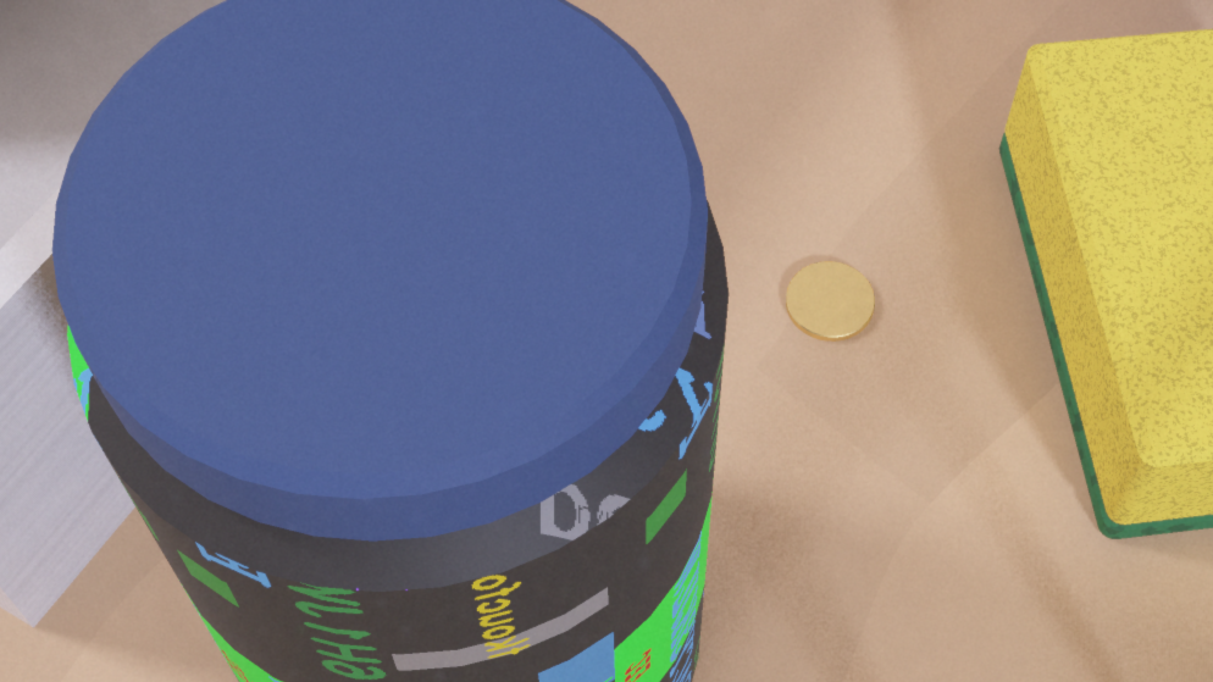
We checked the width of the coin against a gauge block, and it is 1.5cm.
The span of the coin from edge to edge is 1.5cm.
